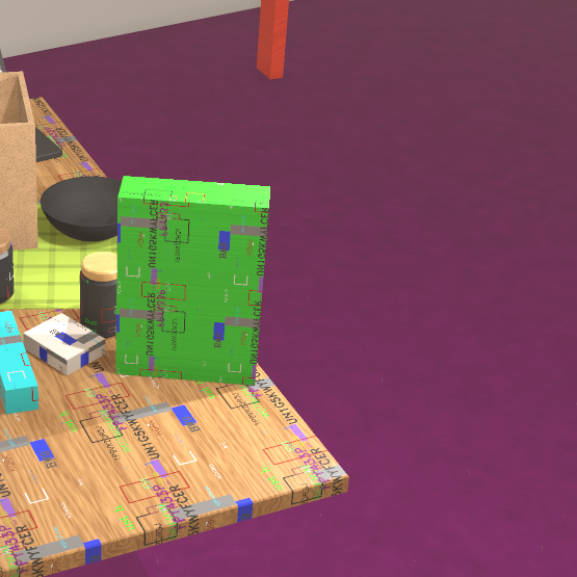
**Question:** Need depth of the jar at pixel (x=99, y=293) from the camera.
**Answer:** About 1.94 m.

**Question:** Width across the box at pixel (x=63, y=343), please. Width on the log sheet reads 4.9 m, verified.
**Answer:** 4.9 m can't be right. It looks like about 0.1 m.

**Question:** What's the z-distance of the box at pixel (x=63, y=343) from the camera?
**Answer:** About 1.92 m.

